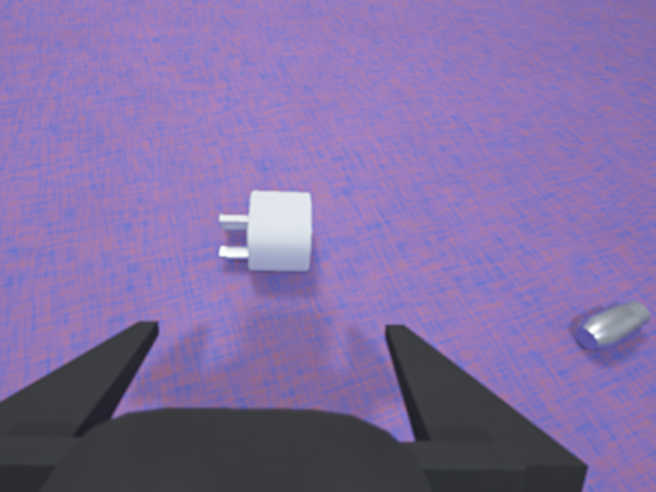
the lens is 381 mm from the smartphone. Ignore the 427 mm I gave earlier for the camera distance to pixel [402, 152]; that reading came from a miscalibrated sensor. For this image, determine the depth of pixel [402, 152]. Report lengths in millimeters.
349
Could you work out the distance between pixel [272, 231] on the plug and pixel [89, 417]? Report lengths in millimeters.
155
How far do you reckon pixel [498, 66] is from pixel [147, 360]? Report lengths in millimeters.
438
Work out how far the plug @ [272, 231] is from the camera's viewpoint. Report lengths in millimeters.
239
